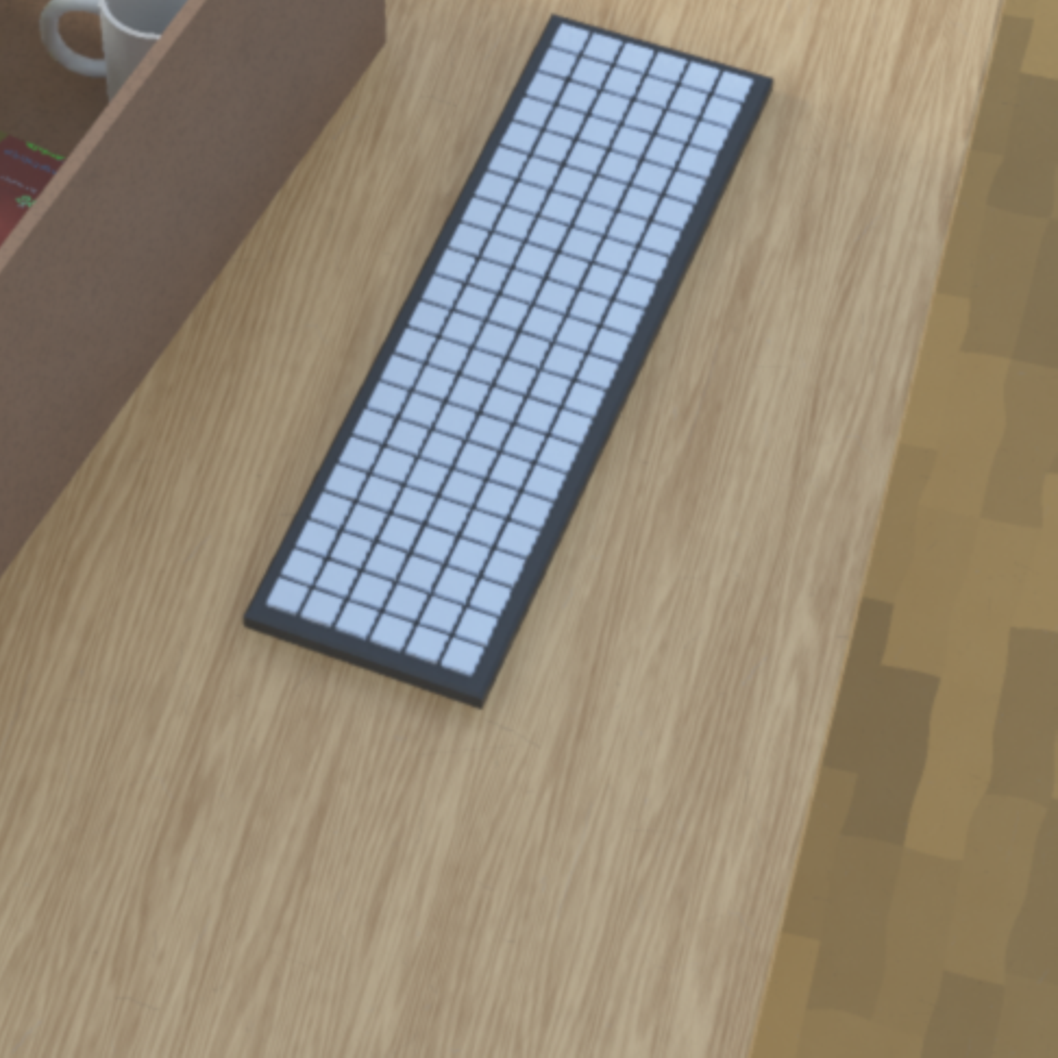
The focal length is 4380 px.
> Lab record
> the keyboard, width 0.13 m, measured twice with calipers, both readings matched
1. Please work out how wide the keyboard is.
0.13 m
